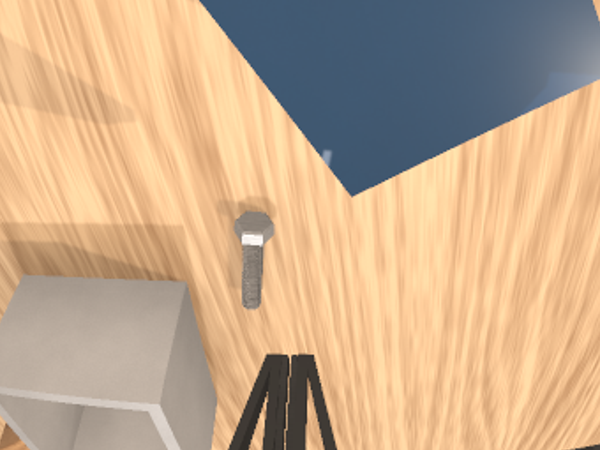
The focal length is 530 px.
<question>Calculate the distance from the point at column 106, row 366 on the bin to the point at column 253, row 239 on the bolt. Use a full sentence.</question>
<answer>The 3D distance between the point at column 106, row 366 on the bin and the point at column 253, row 239 on the bolt comes to 7.4 cm.</answer>
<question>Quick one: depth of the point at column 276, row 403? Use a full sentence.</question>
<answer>The point at column 276, row 403 is at a depth of 11.9 cm.</answer>
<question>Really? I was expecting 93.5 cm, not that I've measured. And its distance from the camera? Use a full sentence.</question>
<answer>The range from the camera to the point at column 276, row 403 is 11.9 cm.</answer>
